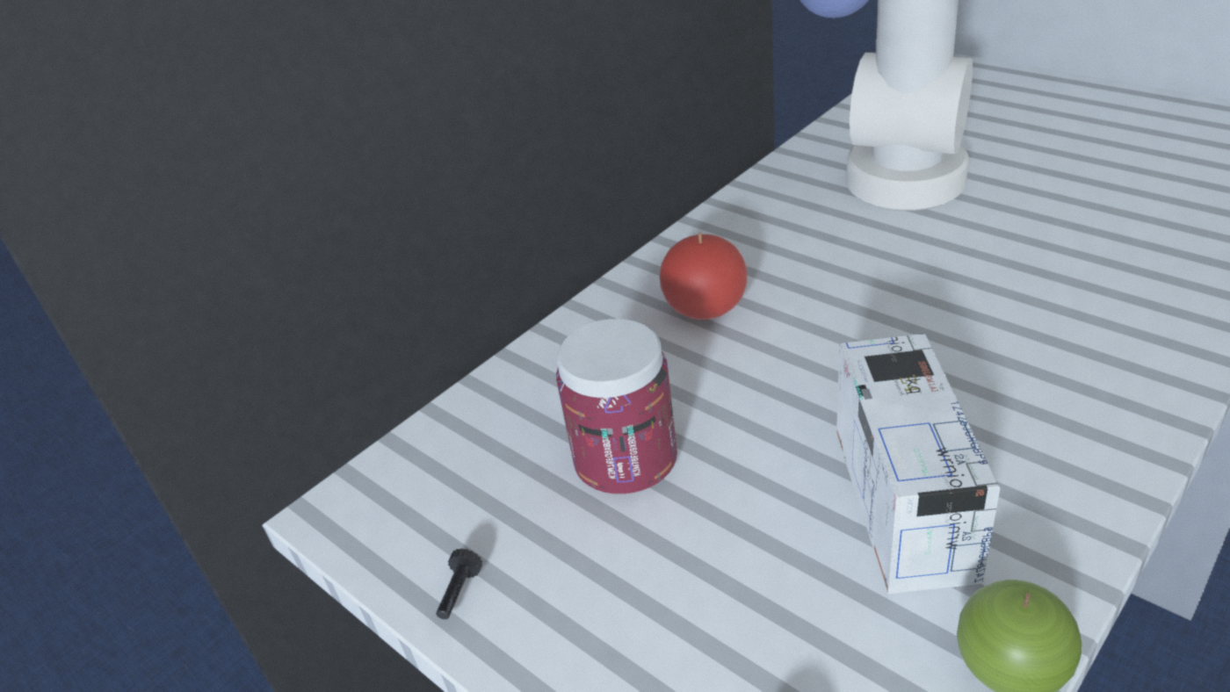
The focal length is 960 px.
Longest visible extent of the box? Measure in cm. 17.8 centimeters.
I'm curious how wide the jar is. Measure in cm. 8 centimeters.
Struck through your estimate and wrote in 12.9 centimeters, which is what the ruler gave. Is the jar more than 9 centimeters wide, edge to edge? Yep.
